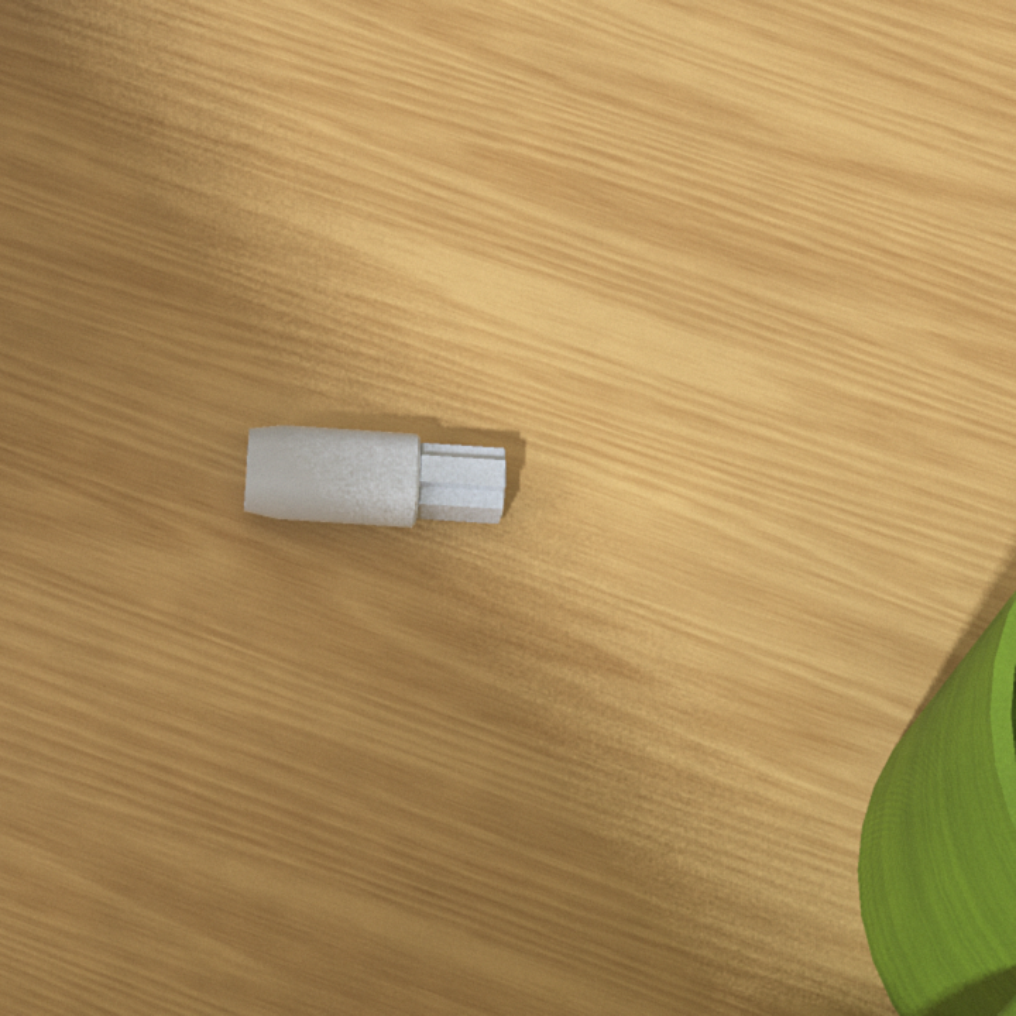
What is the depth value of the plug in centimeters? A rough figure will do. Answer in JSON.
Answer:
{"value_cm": 49}
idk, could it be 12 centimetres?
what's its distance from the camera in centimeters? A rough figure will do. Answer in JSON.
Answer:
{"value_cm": 49}
